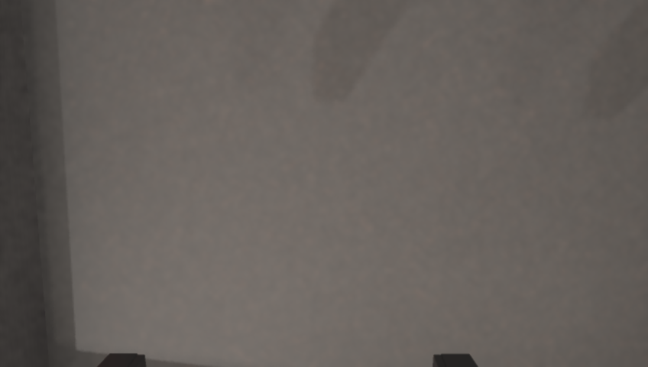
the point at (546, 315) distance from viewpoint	15 cm.
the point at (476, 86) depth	13.3 cm.
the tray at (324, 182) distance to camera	14.3 cm.
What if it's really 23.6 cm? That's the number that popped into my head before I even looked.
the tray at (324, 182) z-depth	14.3 cm.
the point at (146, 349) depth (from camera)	16.3 cm.
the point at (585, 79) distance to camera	13 cm.
